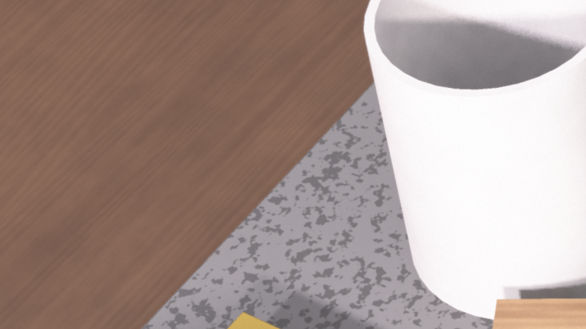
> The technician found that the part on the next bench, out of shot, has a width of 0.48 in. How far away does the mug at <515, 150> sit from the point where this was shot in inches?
25.9 in
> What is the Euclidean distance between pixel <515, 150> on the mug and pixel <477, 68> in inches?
2.9 in
